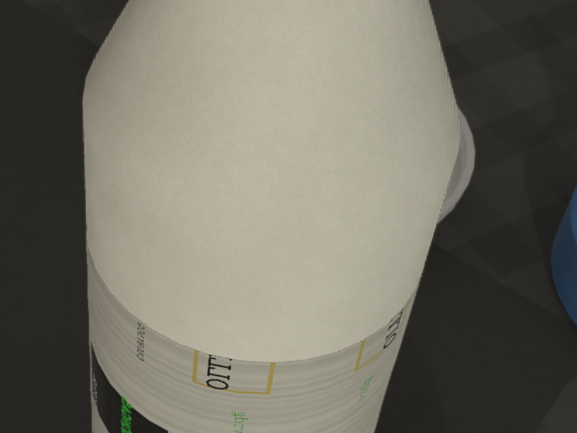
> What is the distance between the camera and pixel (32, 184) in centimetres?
Around 46.7 cm.
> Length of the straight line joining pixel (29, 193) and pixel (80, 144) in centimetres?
Around 3.3 cm.
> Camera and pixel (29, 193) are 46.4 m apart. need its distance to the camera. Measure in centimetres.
It looks closer to 46.4 cm, so I'd double-check that 46.4 m.
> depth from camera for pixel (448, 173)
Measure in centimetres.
Around 22.9 cm.
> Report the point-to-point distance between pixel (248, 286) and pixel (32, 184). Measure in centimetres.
Around 26.5 cm.
